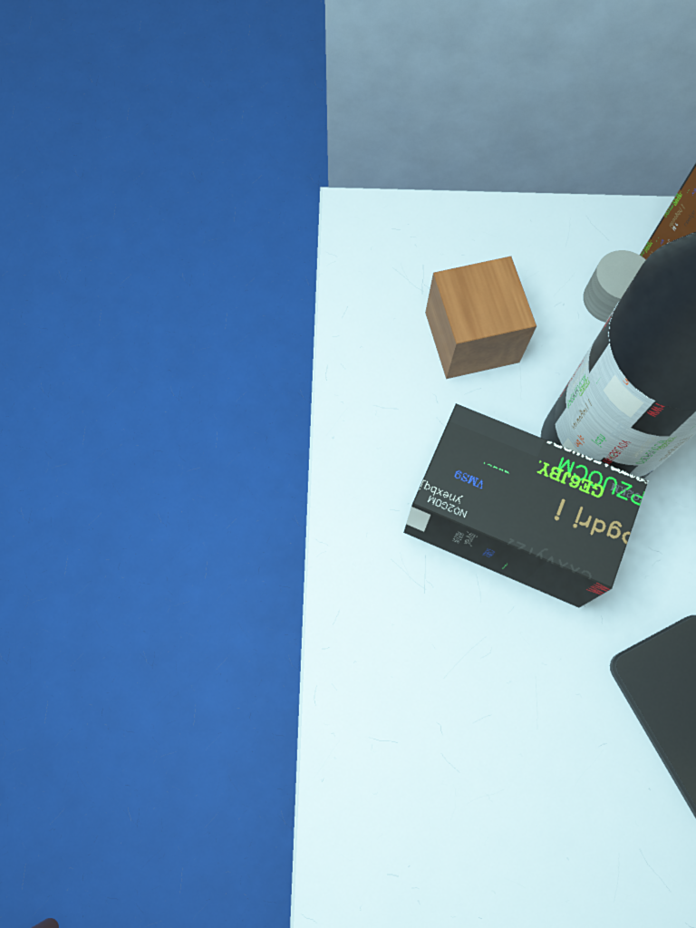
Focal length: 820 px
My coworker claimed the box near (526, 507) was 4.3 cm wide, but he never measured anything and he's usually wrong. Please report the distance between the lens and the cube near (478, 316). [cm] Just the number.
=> 52.9
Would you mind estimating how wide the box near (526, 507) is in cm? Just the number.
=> 12
